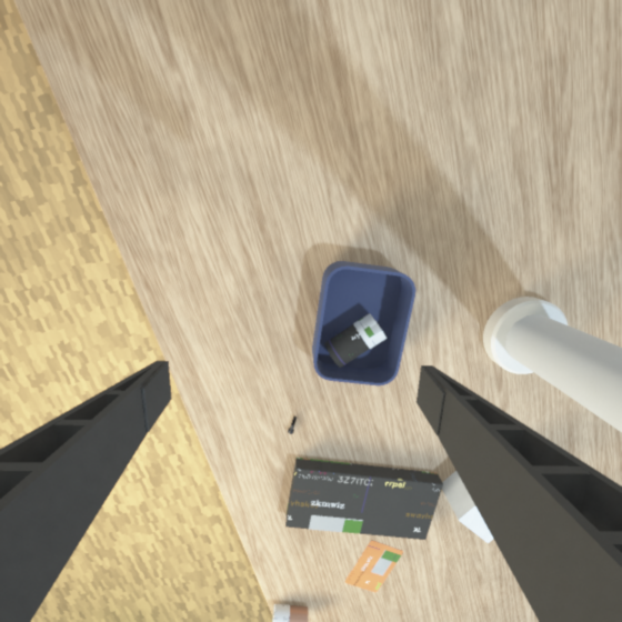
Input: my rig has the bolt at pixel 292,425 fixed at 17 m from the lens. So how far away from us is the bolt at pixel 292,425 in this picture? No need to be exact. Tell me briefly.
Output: That 17 m doesn't fit this picture. I'd estimate 17 in.
